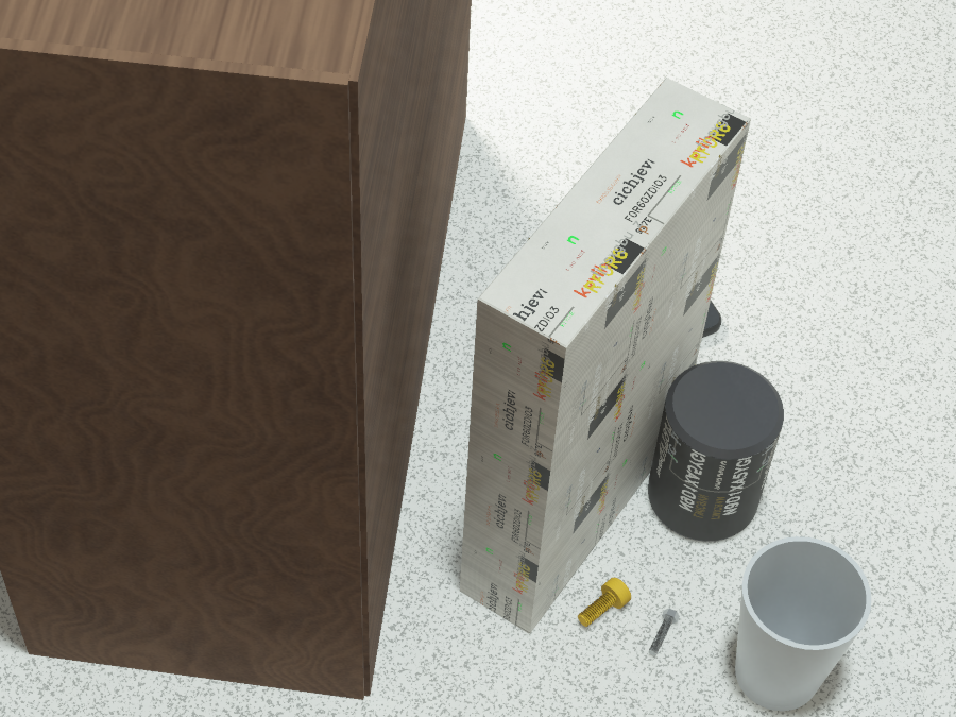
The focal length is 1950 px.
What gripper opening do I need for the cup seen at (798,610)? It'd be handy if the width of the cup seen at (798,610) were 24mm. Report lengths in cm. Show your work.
Depth ≈ 115.5 cm
Endpoints: (740, 619), (860, 629)
Span in the image = √((860 - 740)² + (629 - 619)²) = 120 px
Real span = depth · span in the image / focal length = 115.5 · 120 / 1950 = 7.1 cm
